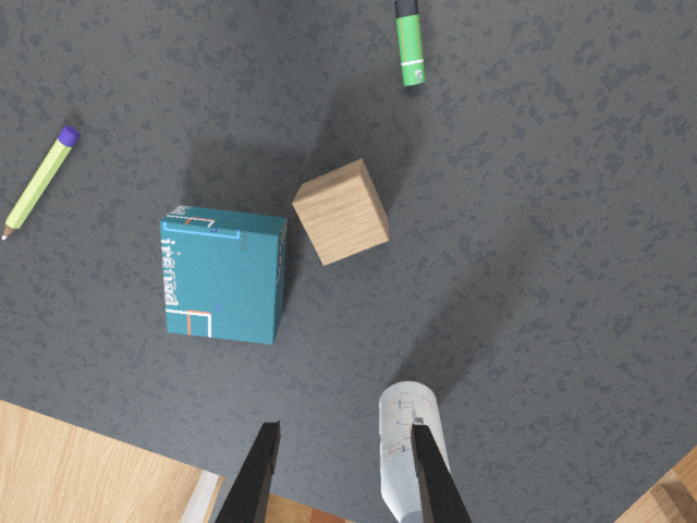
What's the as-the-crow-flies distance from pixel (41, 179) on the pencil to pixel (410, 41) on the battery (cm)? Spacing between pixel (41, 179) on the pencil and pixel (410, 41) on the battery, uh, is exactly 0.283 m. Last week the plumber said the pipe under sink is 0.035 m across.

28.3

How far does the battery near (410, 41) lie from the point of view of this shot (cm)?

28.8

